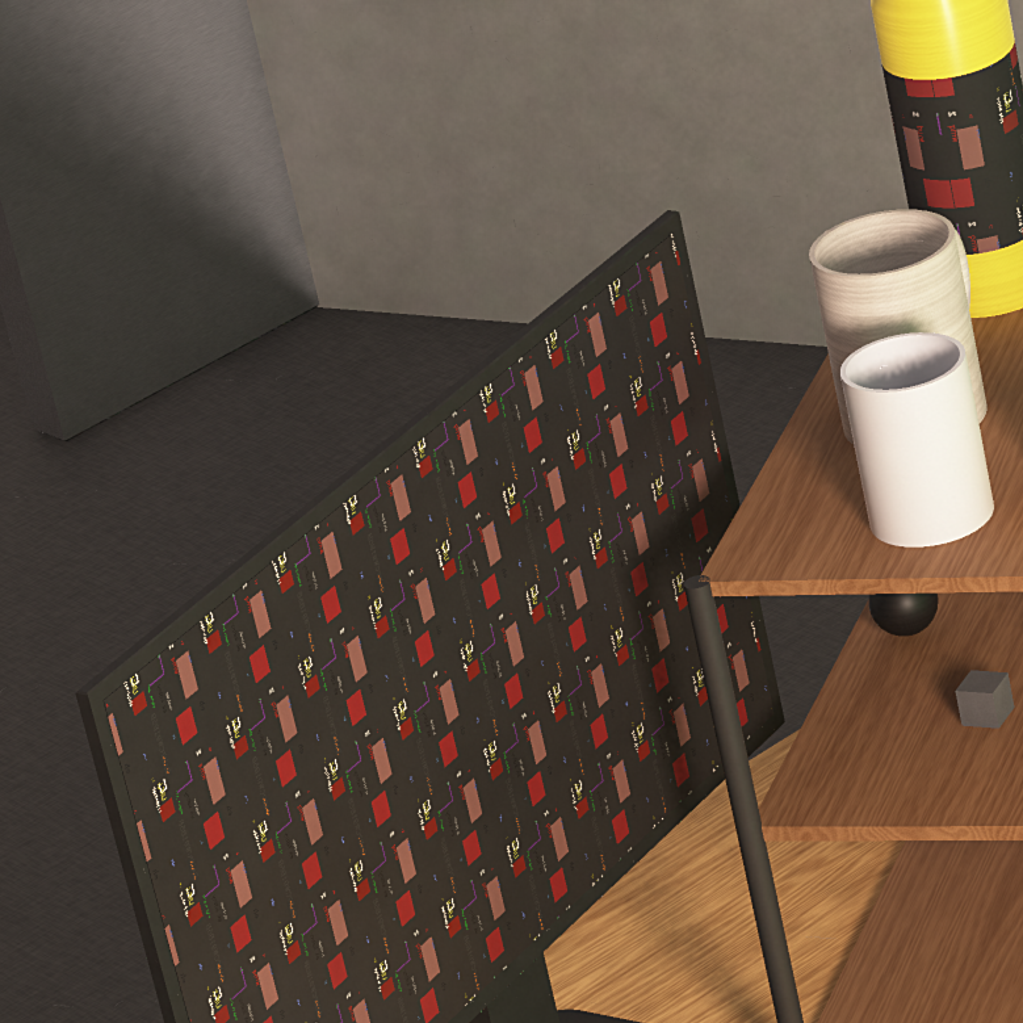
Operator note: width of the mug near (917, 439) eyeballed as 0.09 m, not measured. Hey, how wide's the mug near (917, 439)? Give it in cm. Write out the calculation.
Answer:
Distance ≈ 317.2 cm
Endpoints: (855, 452), (979, 427)
Size in the image = √((979 - 855)² + (452 - 427)²) = 126 px
Focal length ≈ 6010 px
Real size = distance · size in the image / focal length = 317.2 · 126 / 6010 = 6.7 cm
